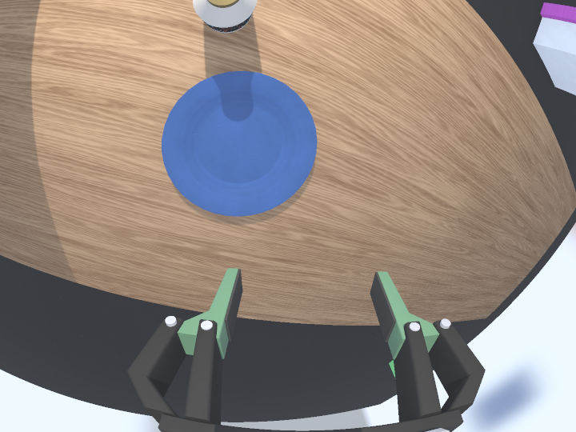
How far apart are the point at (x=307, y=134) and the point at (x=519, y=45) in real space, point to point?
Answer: 1546 mm
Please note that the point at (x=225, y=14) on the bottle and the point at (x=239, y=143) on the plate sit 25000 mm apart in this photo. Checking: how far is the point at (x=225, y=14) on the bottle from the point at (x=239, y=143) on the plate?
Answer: It looks closer to 185 mm, so I'd double-check that 25000 mm.
